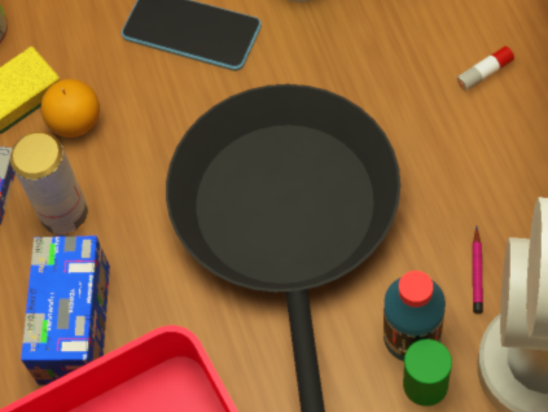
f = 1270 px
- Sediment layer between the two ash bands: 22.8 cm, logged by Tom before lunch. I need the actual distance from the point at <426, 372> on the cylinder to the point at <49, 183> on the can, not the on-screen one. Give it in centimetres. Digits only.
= 40.4
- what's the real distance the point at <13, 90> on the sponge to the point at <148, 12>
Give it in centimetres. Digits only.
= 18.3
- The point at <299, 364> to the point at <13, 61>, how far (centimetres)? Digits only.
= 49.3
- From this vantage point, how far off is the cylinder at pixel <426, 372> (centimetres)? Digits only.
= 117.2
